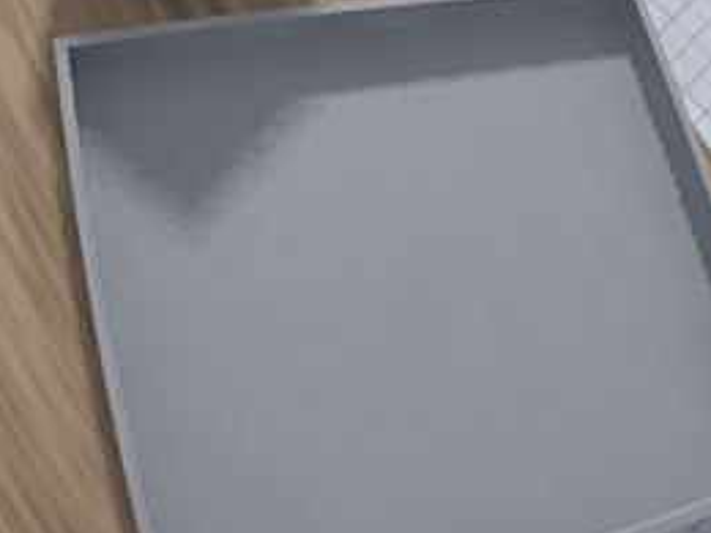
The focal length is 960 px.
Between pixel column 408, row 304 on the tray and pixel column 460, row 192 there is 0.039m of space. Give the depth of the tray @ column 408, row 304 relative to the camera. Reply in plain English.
The z-distance from the camera to the tray @ column 408, row 304 is 0.272m.
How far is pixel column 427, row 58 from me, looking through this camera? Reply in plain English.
Seen from the camera, pixel column 427, row 58 lies at a depth of 0.297m.
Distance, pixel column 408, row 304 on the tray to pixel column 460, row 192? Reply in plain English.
Taking depth into account, pixel column 408, row 304 on the tray and pixel column 460, row 192 are 0.039m apart.
